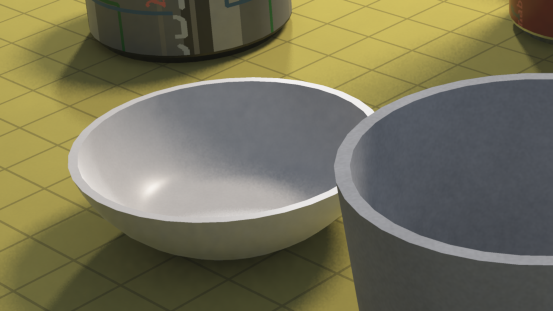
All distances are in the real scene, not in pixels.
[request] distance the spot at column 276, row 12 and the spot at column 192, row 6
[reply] 0.04 meters
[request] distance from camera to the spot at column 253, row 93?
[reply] 0.541 meters
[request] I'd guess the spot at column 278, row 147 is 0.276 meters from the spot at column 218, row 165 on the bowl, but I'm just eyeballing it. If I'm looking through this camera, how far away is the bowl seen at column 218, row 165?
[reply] 0.535 meters
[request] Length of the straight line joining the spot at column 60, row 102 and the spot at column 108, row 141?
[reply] 0.09 meters
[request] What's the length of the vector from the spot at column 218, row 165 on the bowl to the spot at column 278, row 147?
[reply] 0.021 meters
